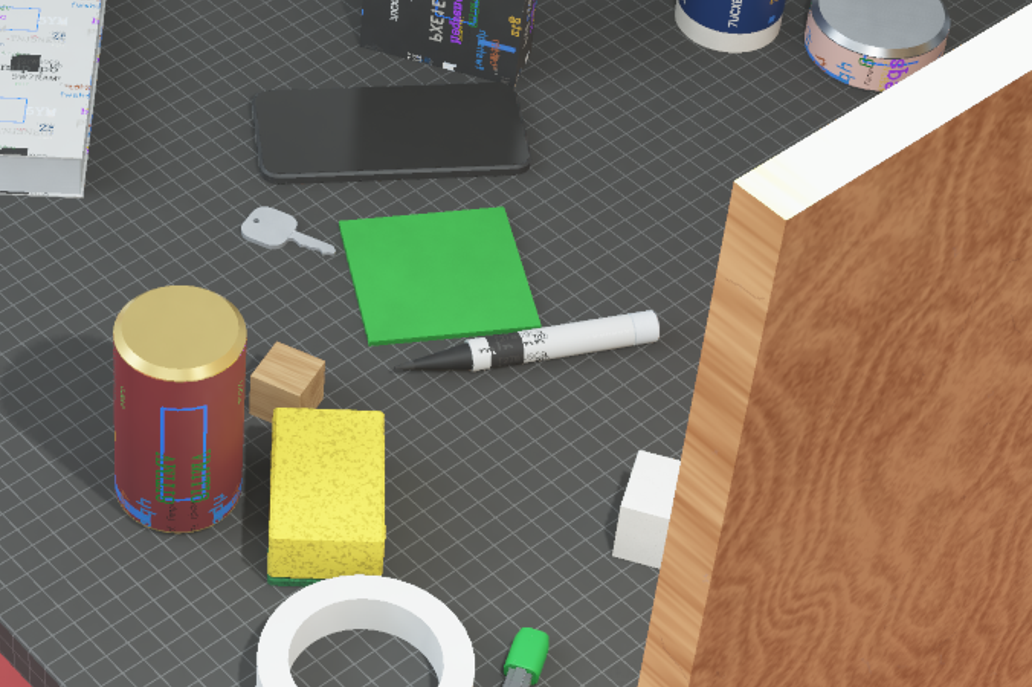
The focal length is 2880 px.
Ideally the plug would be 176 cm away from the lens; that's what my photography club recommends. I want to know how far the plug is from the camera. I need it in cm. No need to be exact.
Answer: approximately 141 cm
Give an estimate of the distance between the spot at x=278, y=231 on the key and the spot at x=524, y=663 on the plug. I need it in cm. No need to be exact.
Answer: approximately 34 cm
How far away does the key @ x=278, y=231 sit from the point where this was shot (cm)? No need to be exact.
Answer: approximately 164 cm
